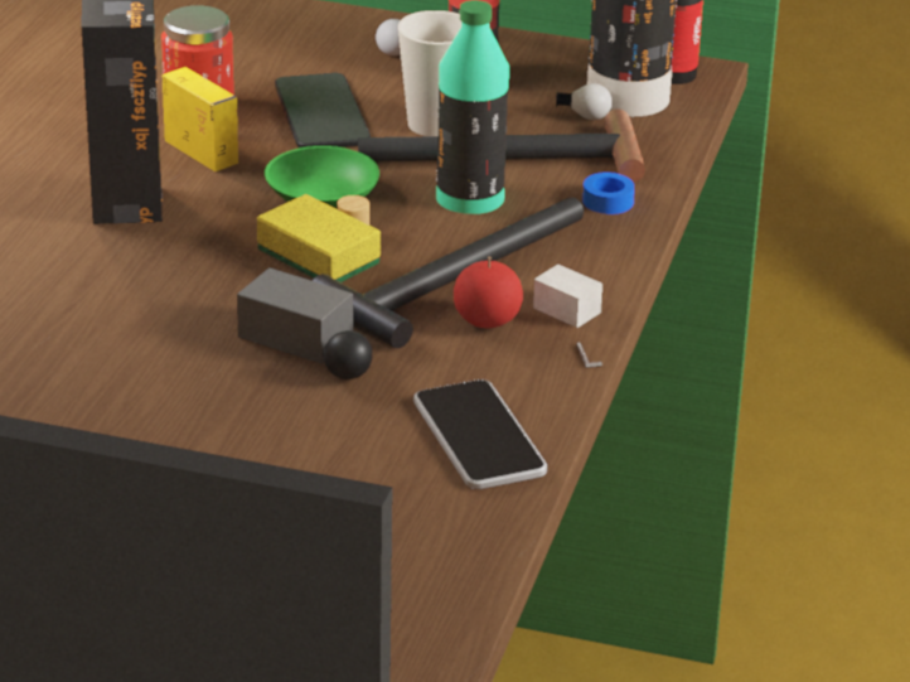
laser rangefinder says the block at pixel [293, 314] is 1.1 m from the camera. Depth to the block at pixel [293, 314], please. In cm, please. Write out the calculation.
Distance = 110.0 cm (your figure)
Answer: 110.0 cm
